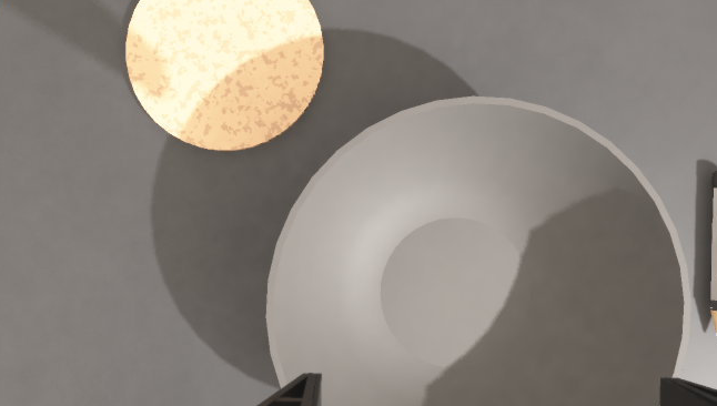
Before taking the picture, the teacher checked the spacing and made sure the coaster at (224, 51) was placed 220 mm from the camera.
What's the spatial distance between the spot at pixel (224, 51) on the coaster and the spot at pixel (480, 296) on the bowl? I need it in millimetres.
Straight line: 129 mm.
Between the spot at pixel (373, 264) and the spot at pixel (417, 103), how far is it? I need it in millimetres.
I get 62 mm.
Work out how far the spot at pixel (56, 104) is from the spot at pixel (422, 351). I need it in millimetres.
Straight line: 162 mm.
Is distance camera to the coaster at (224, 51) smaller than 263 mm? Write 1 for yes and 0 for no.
1
